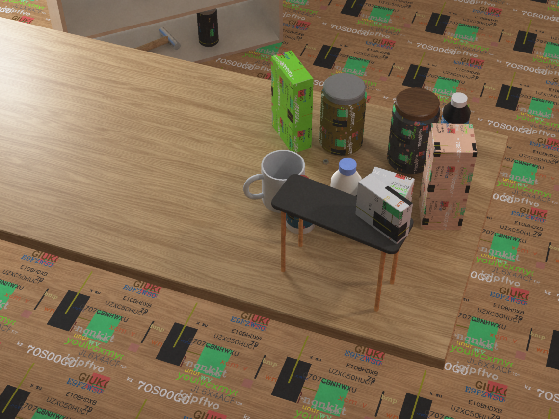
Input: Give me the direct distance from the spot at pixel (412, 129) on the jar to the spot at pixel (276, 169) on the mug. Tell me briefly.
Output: Straight line: 0.26 m.
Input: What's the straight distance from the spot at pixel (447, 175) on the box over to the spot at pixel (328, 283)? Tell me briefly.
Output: Looks like 0.27 m.
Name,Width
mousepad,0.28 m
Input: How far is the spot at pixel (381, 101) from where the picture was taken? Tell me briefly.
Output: Approximately 3.09 m.
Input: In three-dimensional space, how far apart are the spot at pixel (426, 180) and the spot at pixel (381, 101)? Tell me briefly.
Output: roughly 1.5 m
